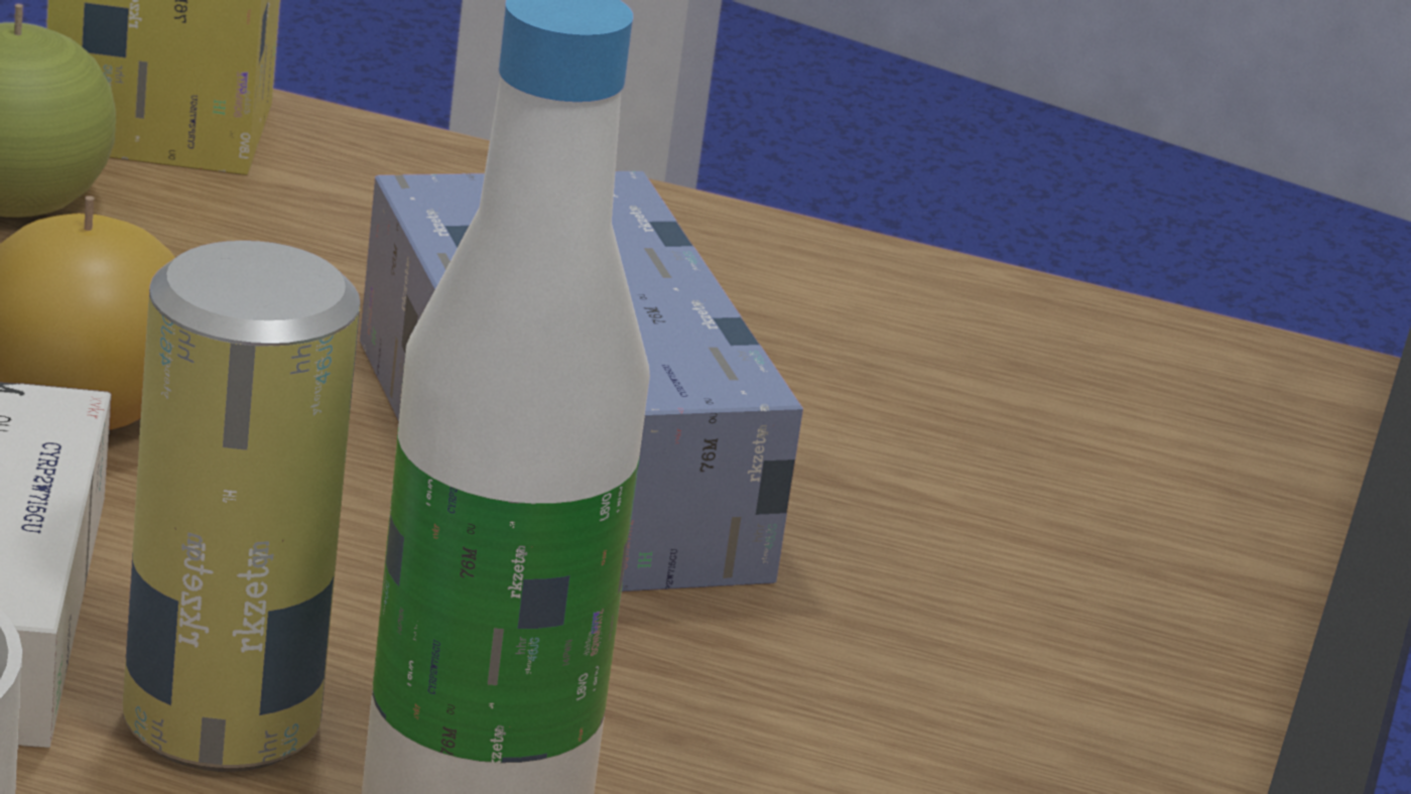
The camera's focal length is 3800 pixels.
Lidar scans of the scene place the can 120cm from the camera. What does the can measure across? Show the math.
Depth: about 120.0 cm (from the question)
Edge pixels: (136, 497), (340, 515)
Size in pixels = sqrt((340 - 136)^2 + (515 - 497)^2) = 205 px
True size = depth * size in pixels / focal length = 120.0 * 205 / 3800 = 6.5 cm
